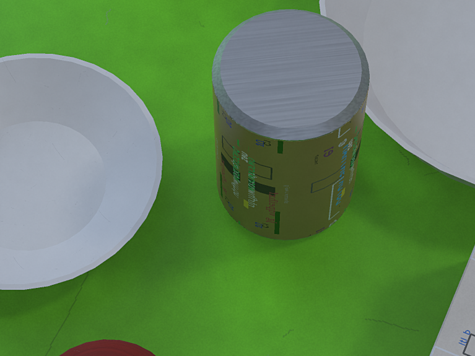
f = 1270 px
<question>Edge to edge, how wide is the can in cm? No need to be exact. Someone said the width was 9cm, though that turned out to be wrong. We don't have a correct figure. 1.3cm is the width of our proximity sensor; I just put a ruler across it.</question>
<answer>approx. 7cm</answer>
